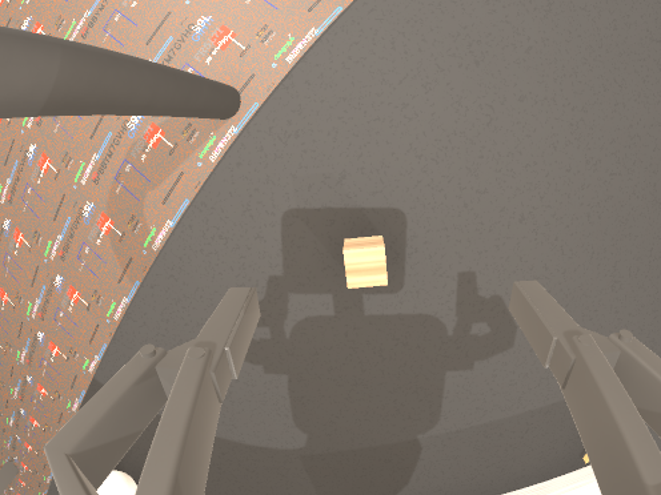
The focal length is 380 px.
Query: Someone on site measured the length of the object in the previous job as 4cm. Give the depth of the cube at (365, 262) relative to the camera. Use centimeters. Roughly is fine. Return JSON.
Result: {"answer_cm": 19}
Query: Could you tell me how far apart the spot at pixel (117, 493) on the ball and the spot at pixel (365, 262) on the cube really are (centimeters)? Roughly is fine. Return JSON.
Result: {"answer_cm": 30}
